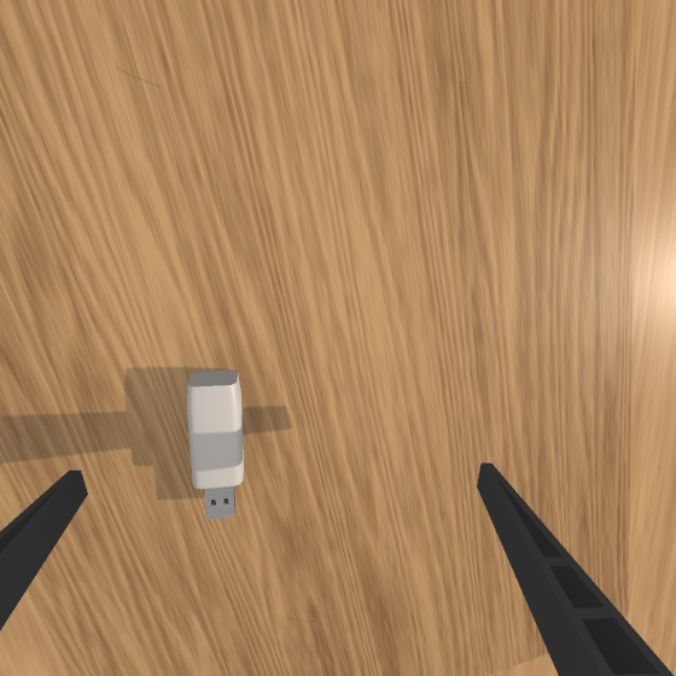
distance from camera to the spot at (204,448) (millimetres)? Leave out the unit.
112

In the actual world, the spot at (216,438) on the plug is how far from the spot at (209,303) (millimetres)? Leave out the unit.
37

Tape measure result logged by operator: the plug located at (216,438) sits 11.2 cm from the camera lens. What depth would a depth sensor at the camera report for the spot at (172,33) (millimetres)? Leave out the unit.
98

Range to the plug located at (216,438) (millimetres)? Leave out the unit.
112

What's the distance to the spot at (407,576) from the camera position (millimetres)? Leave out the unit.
154

